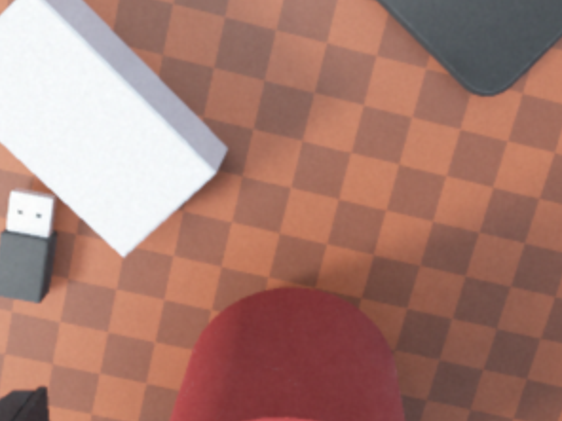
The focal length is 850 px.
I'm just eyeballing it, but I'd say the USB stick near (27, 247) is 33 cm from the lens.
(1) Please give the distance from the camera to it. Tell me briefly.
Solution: The depth of the USB stick near (27, 247) is 25.6 cm.
